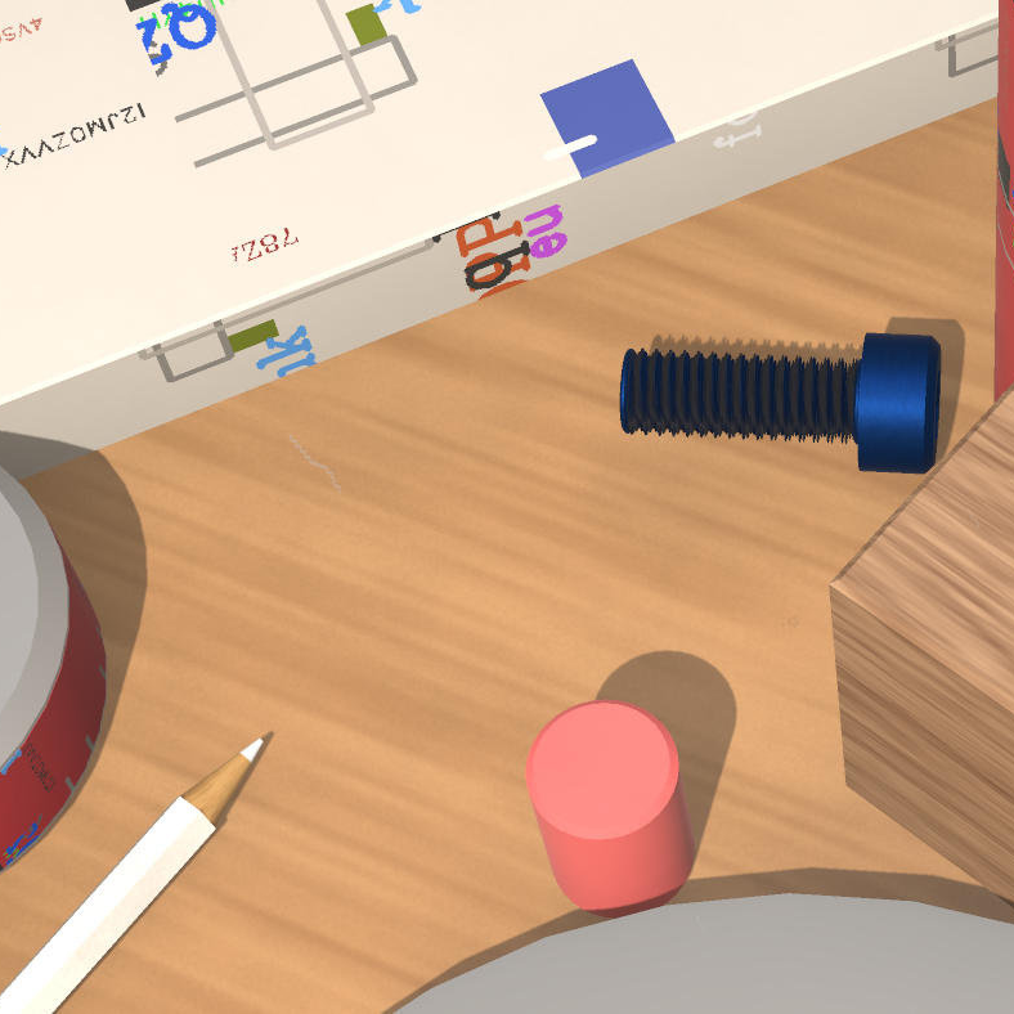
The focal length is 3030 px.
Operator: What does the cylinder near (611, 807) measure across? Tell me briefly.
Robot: 24 mm
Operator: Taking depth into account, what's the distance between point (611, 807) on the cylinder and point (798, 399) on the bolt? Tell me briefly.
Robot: 92 mm
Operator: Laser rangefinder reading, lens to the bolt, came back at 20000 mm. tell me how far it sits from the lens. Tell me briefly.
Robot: About 536 mm, going by the photo. Is 20000 mm a typo?
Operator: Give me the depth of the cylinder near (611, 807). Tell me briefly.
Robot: About 481 mm.
